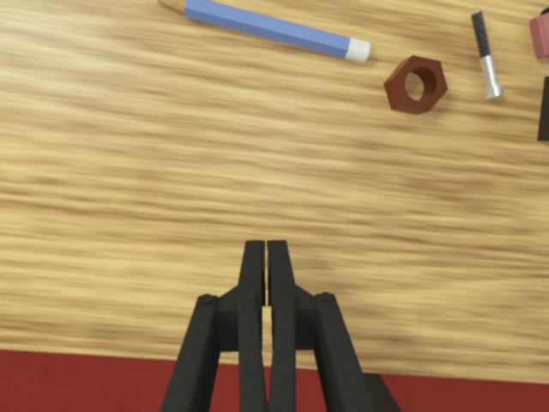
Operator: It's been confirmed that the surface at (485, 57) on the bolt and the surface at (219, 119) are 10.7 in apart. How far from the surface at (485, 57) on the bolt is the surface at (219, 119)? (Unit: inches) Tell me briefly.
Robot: Straight line: 10.7 in.
